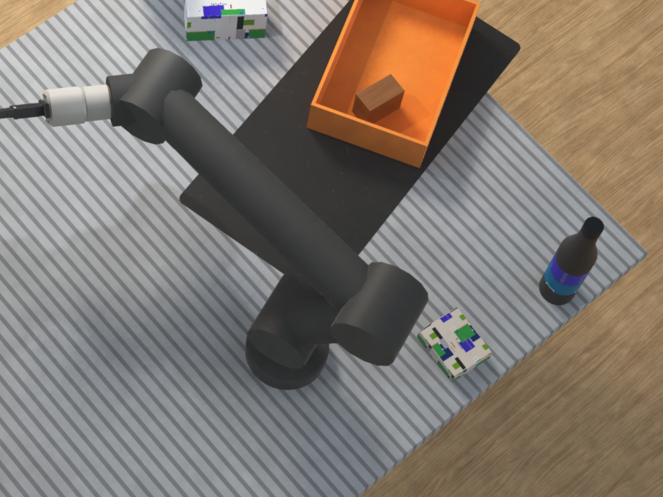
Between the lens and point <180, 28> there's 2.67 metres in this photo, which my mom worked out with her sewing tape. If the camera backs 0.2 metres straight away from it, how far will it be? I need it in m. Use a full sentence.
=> That would be 2.87 metres.
